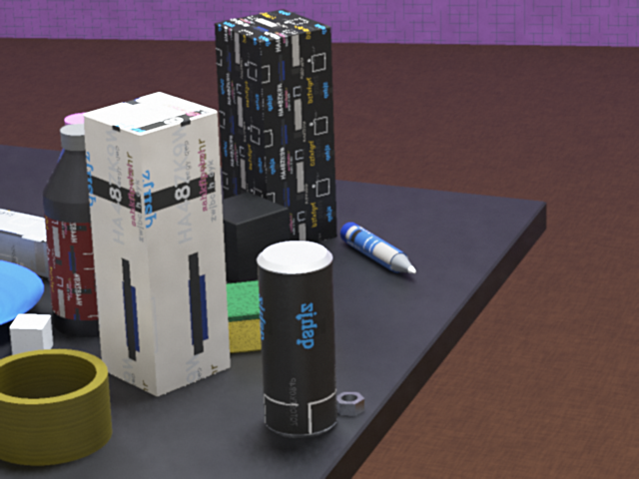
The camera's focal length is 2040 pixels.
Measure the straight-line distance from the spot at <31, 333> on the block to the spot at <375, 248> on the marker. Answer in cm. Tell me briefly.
Close to 32 centimetres.
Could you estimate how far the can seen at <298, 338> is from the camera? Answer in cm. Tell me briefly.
Roughly 143 centimetres from the viewpoint.
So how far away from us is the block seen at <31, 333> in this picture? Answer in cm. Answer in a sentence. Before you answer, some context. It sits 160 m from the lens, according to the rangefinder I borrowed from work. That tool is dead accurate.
Roughly 160 centimetres. The 160 m figure must have the wrong number or unit.
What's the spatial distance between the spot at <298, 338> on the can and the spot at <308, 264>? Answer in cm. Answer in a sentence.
It comes to 5 centimetres.
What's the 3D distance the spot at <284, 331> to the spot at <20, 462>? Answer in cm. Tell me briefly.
Just about 21 centimetres.
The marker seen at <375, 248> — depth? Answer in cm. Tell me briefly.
Looks like 176 centimetres.
